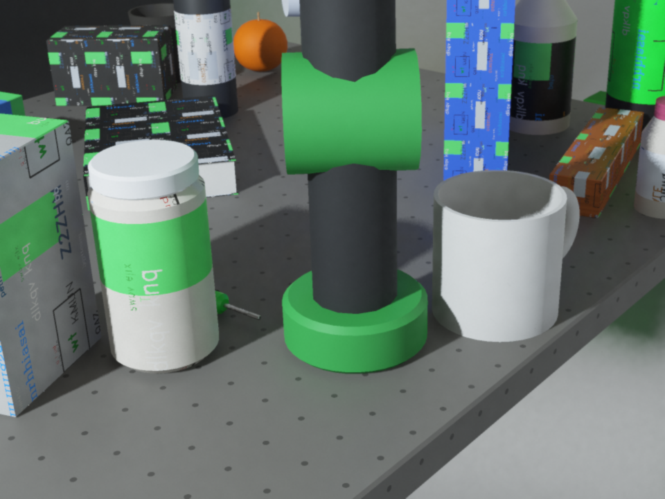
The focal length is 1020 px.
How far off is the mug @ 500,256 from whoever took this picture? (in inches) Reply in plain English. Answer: 25.7 inches or so.
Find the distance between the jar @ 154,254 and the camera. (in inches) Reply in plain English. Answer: It's about 24.2 inches away.
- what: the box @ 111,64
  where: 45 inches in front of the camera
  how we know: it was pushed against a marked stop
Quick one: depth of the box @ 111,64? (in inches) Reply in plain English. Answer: 45 inches, going by the figure you gave.
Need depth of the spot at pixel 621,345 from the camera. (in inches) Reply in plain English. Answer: 82.9 inches.
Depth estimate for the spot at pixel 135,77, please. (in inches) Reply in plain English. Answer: It's 45.2 inches away.
